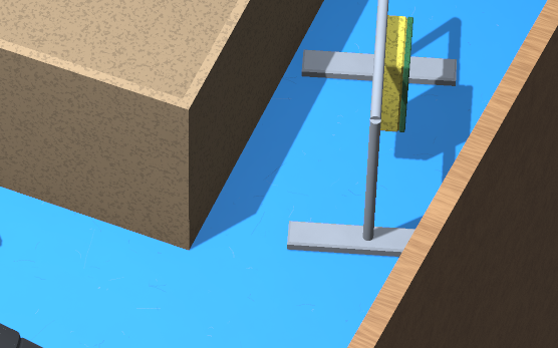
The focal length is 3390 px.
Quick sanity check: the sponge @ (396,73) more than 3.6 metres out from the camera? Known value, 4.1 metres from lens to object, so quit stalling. Yes.
